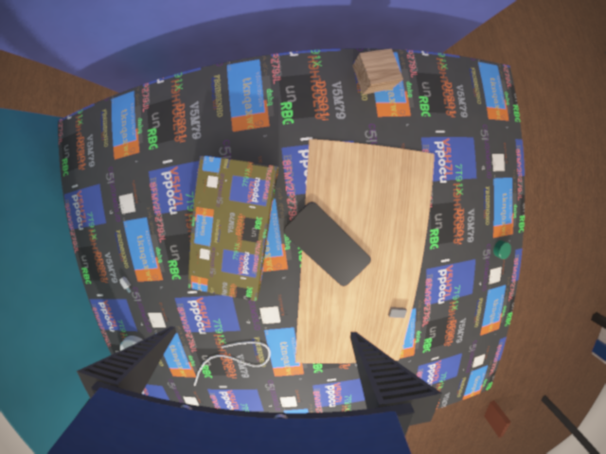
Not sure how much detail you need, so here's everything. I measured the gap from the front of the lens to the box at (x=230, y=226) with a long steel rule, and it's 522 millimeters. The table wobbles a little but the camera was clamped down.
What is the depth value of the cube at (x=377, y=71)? 466 millimeters.
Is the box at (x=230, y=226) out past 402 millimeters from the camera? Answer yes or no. Yes.
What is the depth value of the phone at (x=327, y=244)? 594 millimeters.
